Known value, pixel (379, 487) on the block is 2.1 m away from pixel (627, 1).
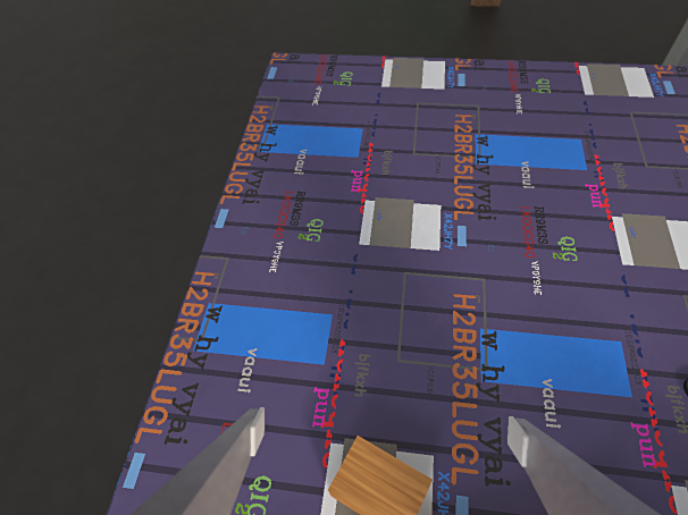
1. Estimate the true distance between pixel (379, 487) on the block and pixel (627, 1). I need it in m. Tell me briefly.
You said it's 2.1 m.
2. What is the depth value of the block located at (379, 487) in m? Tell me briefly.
The depth is 0.22 m.
